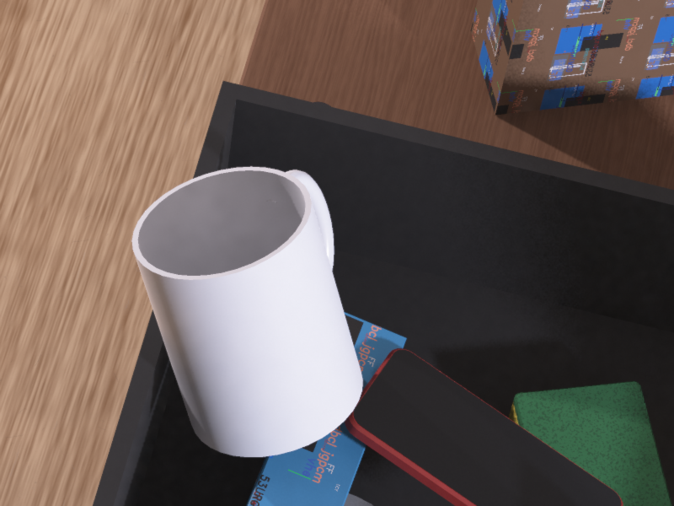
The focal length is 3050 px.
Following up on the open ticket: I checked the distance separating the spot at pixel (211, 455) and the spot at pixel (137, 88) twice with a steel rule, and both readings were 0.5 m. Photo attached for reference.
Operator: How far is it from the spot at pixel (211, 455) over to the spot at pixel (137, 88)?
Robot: 0.5 m
